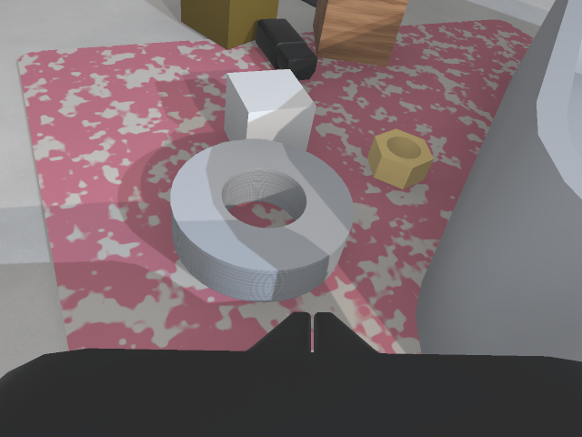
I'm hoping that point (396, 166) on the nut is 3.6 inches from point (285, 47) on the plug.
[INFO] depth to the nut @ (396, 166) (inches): 8
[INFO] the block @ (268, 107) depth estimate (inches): 7.3
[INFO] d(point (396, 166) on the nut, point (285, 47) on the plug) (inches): 4.2
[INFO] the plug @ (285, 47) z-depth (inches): 10.2
